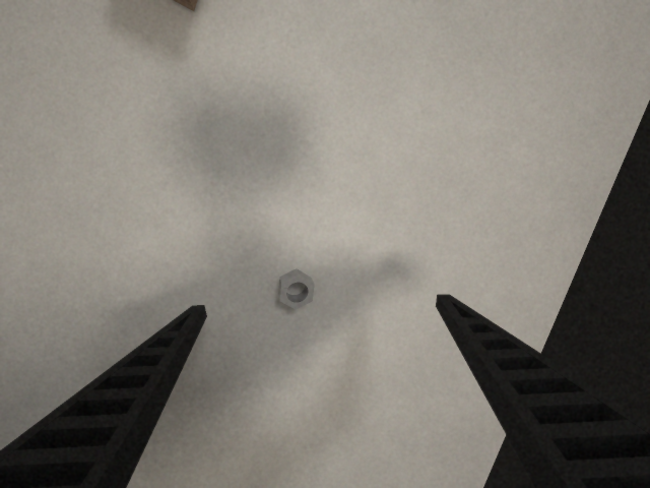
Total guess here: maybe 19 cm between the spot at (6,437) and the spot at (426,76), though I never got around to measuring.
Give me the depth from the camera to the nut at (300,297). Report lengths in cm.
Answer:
15.4 cm
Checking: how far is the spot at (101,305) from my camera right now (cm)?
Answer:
13.6 cm
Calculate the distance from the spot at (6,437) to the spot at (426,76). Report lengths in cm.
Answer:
25.7 cm
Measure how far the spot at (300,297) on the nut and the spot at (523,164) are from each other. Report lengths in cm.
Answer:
14.2 cm
